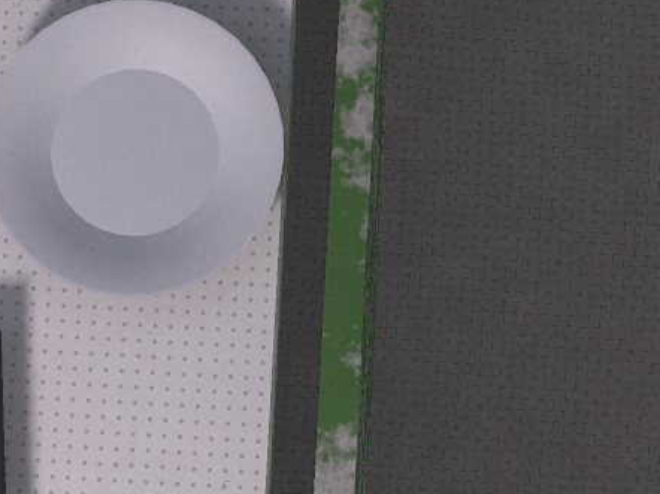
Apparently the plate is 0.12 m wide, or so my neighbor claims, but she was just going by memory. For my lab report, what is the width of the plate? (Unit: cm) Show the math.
Depth ≈ 179.6 cm
Endpoints: (26, 254), (238, 42)
Apparent size = √((238 − 26)² + (254 − 42)²) = 300 px
Focal length ≈ 3290 px
Real size = depth × apparent size ÷ focal length = 179.6 × 300 ÷ 3290 = 16.4 cm
